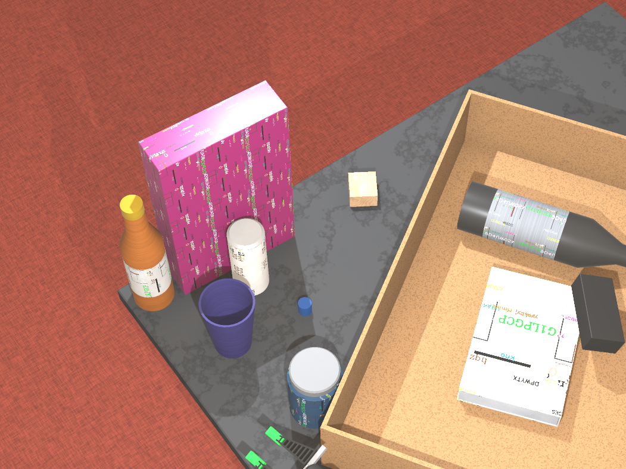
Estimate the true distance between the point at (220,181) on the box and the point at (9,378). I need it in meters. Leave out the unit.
1.33
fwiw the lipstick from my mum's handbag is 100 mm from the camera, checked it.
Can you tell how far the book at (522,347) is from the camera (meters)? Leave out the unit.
1.66
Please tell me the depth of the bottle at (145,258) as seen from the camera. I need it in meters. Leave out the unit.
1.62
